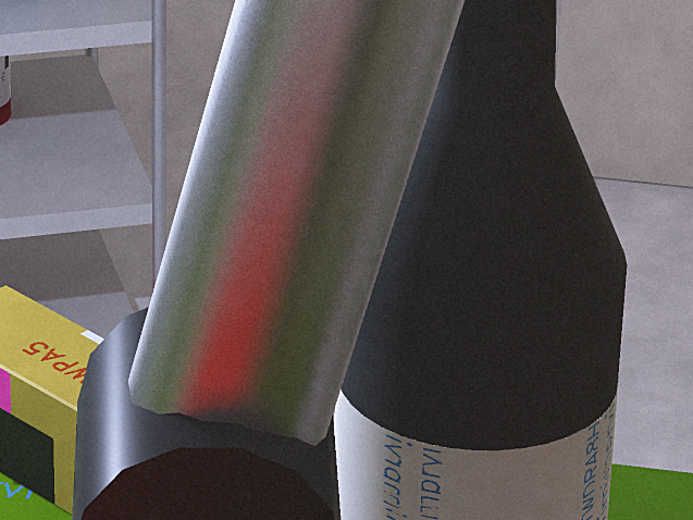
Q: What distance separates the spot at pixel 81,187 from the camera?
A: Around 239.7 centimetres
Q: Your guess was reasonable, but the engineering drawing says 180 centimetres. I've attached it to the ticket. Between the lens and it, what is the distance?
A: 180 centimetres
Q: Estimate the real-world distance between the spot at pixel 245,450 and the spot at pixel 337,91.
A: Around 6.5 centimetres
